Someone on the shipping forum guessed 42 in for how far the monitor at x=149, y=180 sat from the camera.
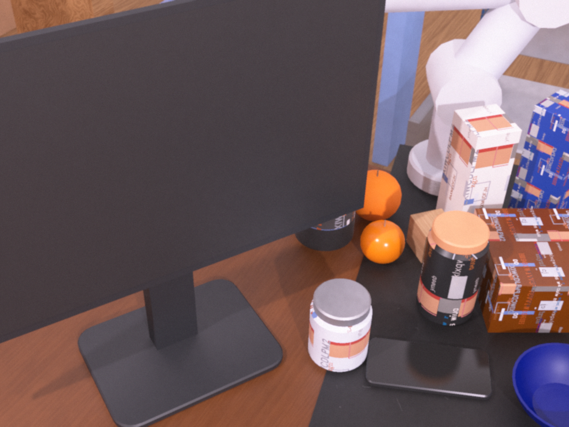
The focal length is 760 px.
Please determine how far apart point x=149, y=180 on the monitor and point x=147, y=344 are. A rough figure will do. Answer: They're about 10 in apart.
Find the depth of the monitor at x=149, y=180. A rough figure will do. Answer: Depth: 30 in.
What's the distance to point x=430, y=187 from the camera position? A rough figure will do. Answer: Its depth is about 47 in.
